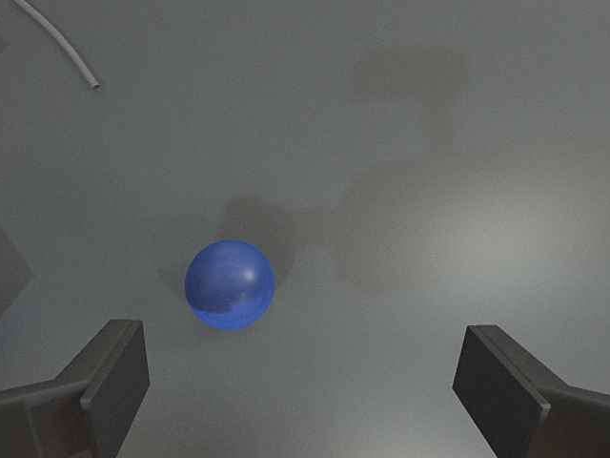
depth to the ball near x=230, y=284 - 12.8 cm
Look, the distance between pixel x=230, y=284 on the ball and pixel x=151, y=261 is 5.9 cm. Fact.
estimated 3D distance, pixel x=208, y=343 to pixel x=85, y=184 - 10.5 cm
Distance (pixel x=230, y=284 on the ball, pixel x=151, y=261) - 5.9 cm
